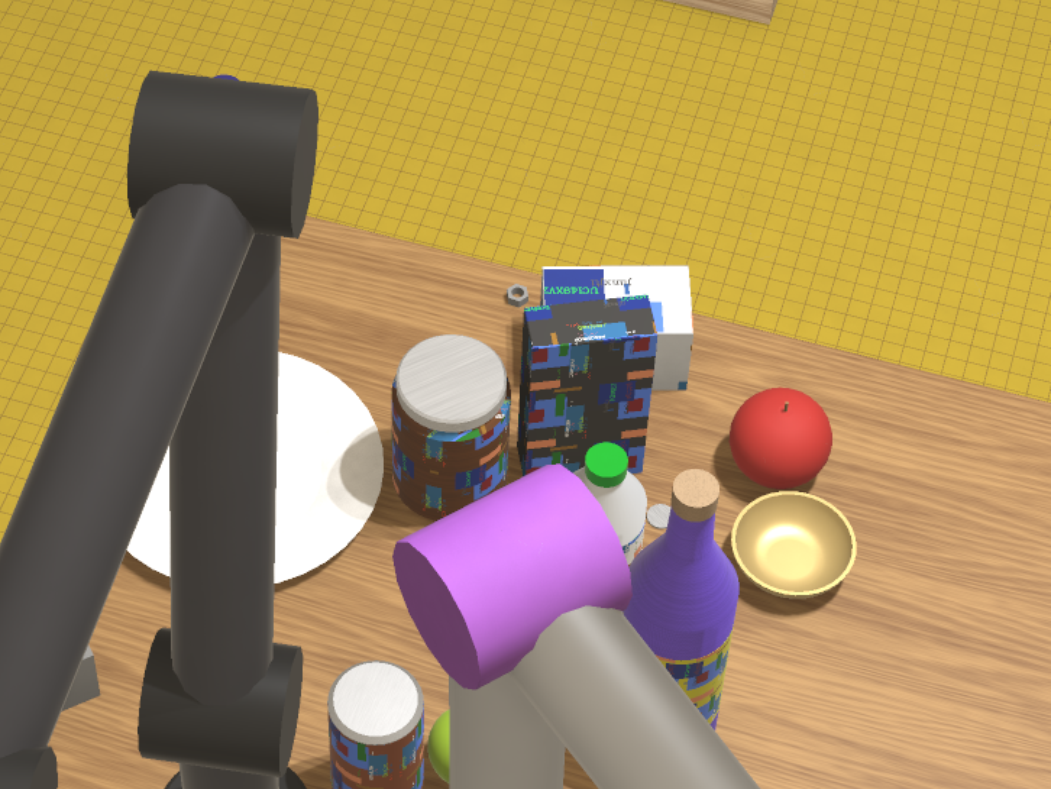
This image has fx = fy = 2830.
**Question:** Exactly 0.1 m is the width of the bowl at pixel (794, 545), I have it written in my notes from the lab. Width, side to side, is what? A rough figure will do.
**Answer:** 0.1 m

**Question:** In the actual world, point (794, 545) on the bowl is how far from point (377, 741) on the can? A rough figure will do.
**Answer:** 0.5 m

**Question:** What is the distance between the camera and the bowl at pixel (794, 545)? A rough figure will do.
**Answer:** 2.4 m

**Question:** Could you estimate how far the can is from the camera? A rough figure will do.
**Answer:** 2.2 m

